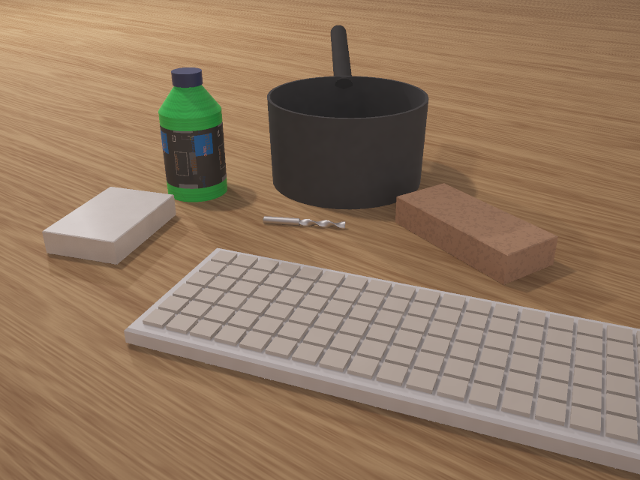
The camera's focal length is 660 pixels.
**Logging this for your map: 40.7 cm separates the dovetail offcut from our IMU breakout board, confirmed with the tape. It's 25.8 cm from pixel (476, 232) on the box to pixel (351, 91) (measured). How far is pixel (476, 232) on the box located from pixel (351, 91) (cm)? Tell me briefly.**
You said it's 25.8cm.

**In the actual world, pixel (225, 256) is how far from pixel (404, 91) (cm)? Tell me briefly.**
28.1cm

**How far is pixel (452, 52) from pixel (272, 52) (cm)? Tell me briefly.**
I get 32.3cm.

